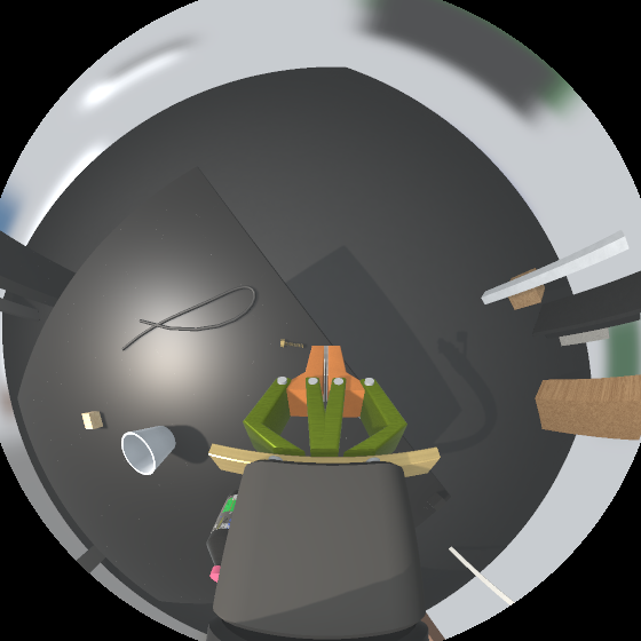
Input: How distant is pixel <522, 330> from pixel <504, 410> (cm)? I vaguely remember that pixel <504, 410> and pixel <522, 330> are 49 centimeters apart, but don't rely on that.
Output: 81.2 centimeters or so.
